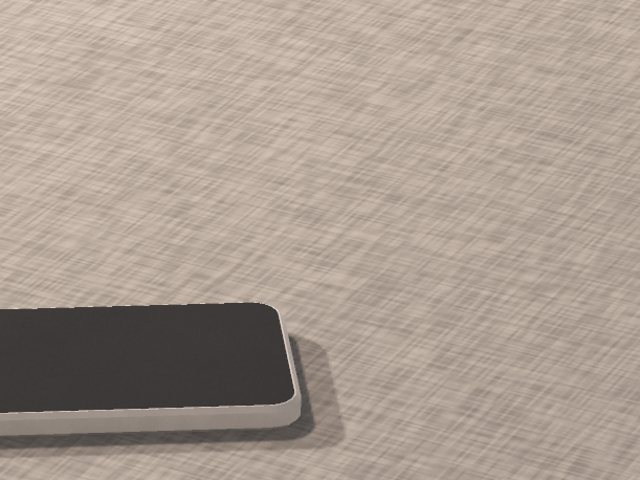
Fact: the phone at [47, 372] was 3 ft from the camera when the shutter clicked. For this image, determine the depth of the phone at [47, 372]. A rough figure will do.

3 ft.

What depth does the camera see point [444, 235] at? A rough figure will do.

3 ft.

